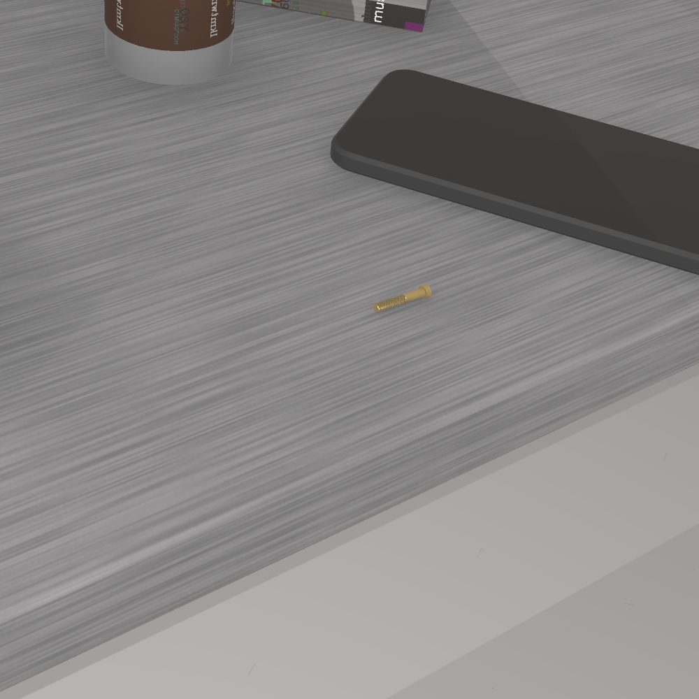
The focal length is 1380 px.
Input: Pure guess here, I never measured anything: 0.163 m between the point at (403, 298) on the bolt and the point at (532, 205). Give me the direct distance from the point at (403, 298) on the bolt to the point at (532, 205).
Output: 0.074 m.
